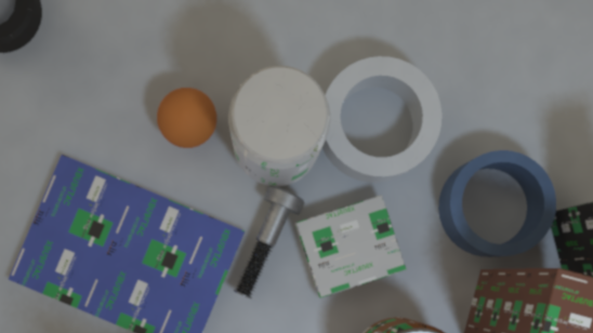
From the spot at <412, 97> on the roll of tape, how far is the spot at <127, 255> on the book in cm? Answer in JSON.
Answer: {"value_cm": 31.1}
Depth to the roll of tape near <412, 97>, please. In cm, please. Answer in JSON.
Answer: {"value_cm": 74.3}
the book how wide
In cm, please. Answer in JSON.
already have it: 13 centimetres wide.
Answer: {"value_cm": 13}
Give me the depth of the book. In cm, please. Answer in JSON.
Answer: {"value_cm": 75.9}
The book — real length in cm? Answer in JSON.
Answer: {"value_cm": 19.1}
